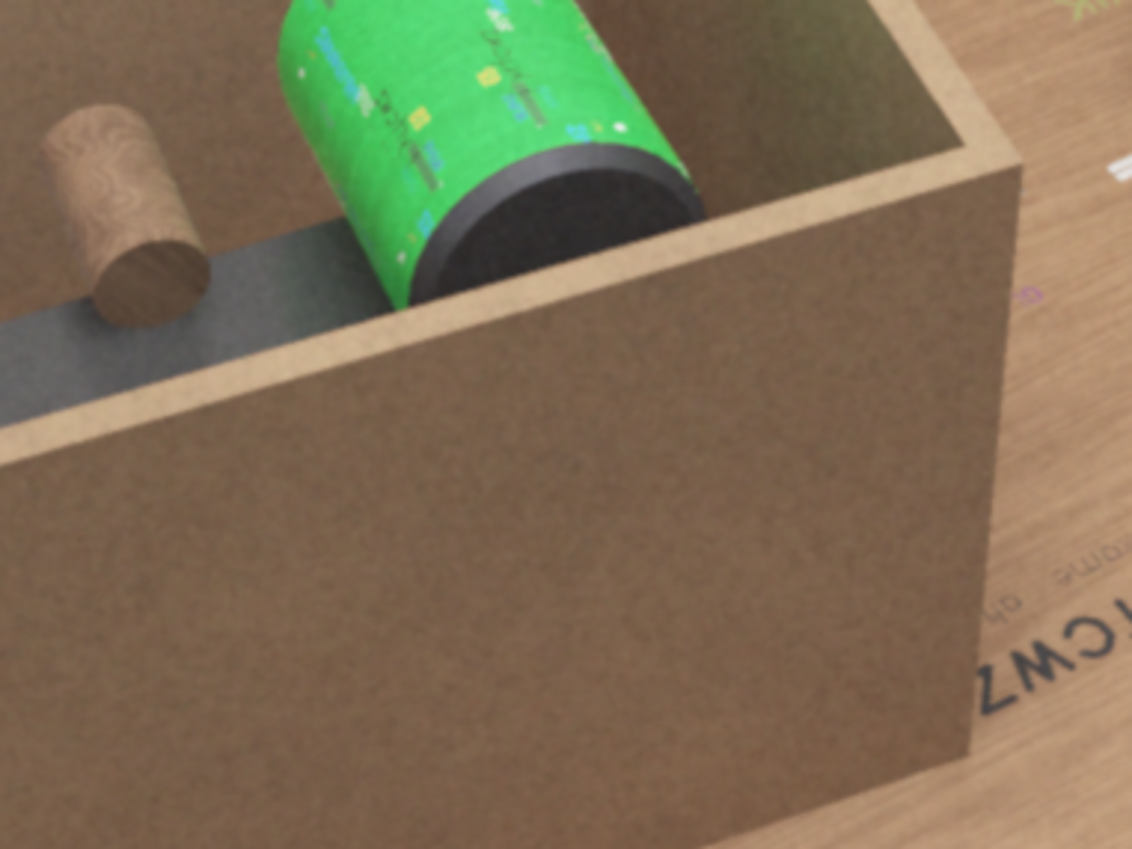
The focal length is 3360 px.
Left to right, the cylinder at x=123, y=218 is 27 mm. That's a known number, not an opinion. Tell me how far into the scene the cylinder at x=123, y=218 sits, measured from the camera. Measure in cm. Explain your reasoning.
Physical span: about 2.7 cm, as given
Edge pixels: (70, 239), (176, 193)
Apparent span = sqrt((176 - 70)^2 + (239 - 193)^2) = 116 px
Distance from the camera = focal length * physical span / apparent span = 3360 * 2.7 / 116 = 78.2 cm
